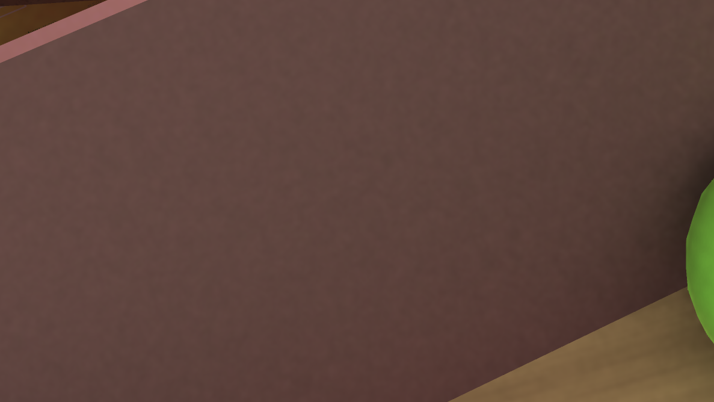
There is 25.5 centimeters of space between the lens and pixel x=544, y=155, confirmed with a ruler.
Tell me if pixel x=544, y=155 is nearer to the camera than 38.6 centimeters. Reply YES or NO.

YES

